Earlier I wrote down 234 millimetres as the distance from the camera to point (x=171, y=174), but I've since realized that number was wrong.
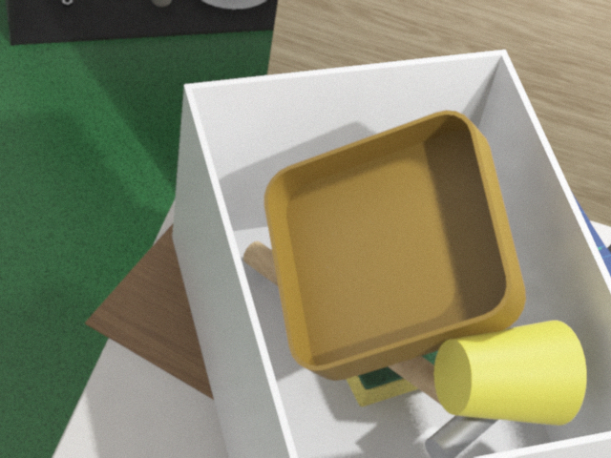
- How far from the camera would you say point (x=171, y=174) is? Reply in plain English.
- About 2365 millimetres.
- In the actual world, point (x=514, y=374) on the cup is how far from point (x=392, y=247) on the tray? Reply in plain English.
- 166 millimetres
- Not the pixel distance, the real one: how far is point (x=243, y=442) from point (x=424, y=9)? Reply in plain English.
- Looks like 698 millimetres.
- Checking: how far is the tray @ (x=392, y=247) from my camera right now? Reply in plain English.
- It's about 1252 millimetres away.
